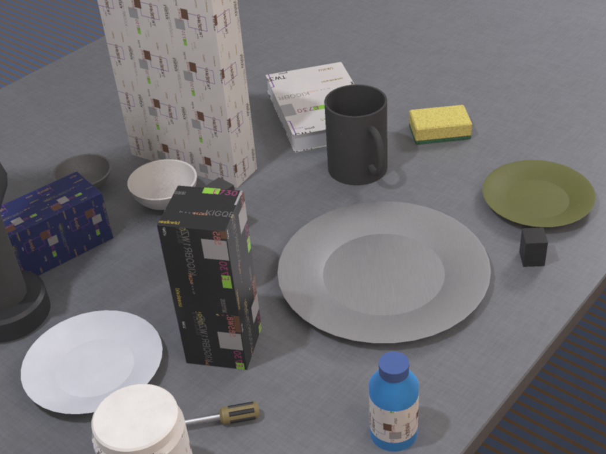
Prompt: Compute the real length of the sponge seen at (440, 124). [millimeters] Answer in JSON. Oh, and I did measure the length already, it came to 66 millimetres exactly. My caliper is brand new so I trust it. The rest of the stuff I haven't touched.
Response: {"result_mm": 66}

